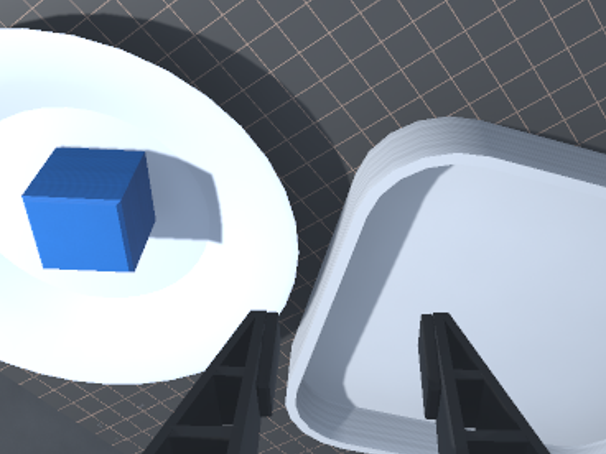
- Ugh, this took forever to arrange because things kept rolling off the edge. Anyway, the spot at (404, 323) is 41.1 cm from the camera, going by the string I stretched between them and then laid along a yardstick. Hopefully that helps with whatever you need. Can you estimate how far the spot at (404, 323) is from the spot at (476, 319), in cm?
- 4.5 cm.
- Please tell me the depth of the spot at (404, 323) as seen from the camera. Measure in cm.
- 41.1 cm.
